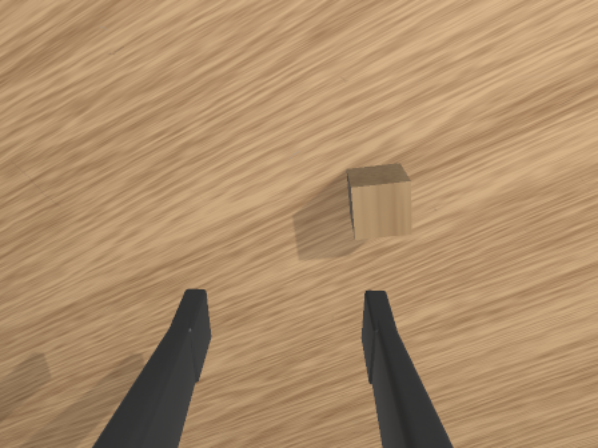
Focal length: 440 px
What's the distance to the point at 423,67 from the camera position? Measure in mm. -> It's roughly 223 millimeters from the lens.
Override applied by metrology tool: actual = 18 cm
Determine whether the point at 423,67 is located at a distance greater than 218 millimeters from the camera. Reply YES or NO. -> NO
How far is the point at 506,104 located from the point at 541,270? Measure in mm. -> Straight line: 86 millimeters.
